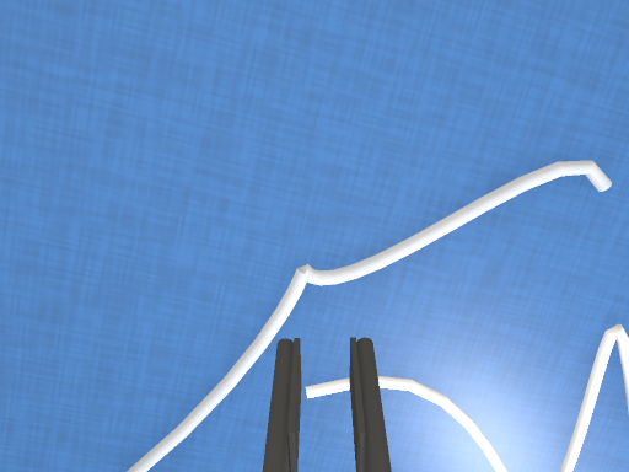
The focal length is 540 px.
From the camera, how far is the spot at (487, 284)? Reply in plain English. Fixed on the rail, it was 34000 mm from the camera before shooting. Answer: That 34000 mm doesn't fit this picture. I'd estimate 230 mm.
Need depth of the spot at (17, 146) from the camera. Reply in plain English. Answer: Around 200 mm.
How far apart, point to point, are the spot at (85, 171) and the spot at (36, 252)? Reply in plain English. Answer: Looks like 39 mm.
